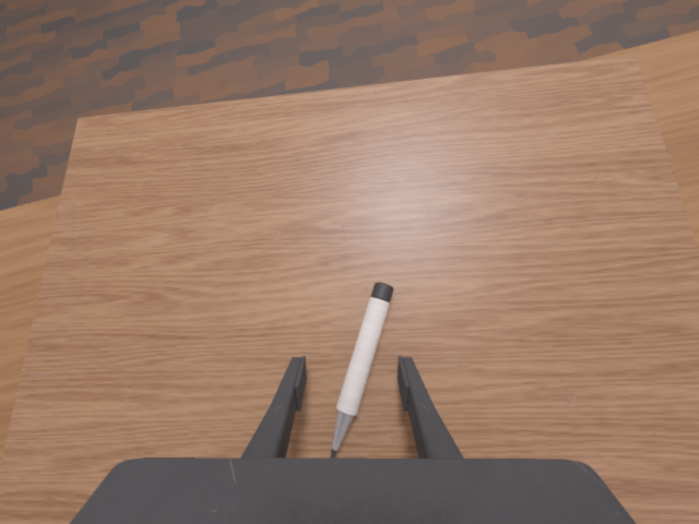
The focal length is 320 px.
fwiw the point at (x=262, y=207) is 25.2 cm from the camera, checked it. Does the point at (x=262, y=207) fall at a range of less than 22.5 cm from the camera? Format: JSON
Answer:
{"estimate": false}
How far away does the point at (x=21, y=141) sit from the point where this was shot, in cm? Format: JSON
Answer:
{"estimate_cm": 135.2}
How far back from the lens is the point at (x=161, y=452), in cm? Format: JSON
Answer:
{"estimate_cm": 21.4}
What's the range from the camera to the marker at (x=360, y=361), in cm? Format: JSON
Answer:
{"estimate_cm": 20.1}
